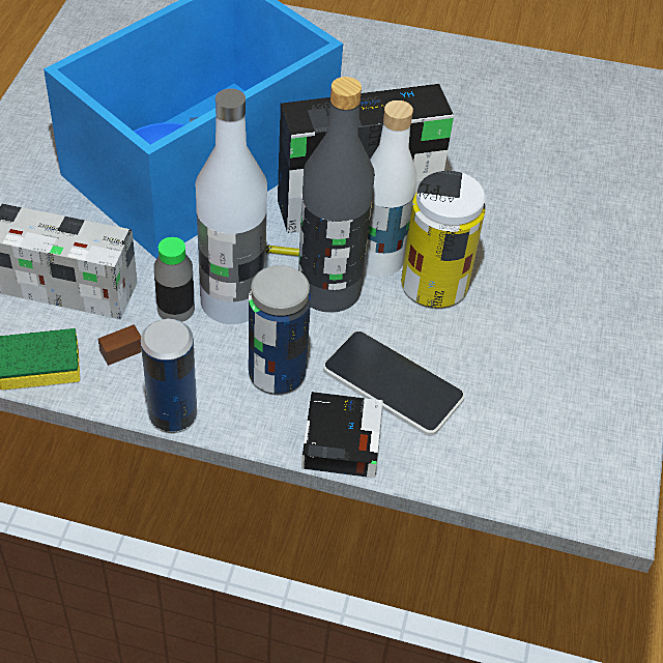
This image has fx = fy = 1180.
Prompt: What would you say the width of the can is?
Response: Somewhere near 52 millimetres.

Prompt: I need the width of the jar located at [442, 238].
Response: Approximately 77 millimetres.

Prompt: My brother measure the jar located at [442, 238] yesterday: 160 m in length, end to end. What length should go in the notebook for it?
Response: Roughly 160 millimetres. The 160 m figure must have the wrong number or unit.

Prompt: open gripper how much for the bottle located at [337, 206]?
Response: I'd say 72 millimetres.

